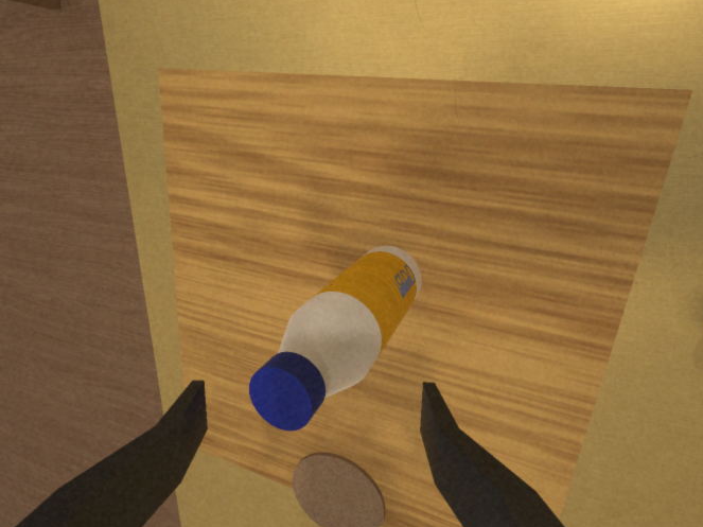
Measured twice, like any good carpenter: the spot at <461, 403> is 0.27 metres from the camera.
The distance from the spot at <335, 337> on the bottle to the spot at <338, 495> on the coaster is 0.22 metres.
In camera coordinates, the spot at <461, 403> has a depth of 0.27 metres.
